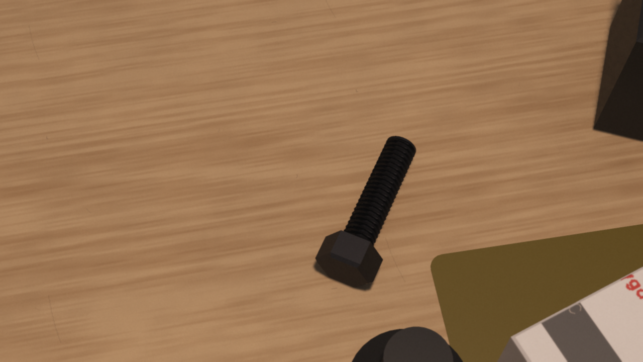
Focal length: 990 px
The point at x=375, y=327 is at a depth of 56.6 cm.
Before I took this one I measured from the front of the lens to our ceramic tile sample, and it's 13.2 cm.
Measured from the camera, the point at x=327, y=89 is 64.6 cm away.
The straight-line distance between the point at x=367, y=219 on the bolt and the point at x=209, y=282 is 9.9 cm.
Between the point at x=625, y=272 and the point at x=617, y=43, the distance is 14.5 cm.
